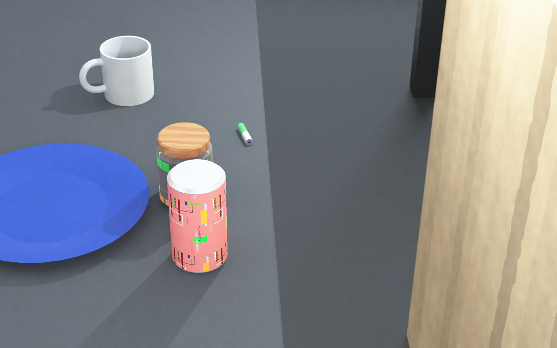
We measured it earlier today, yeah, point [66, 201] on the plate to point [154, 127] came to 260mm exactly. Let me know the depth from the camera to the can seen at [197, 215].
~1384mm

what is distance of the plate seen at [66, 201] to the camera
~1584mm

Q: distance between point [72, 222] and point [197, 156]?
~223mm

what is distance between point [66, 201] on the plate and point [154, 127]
260mm

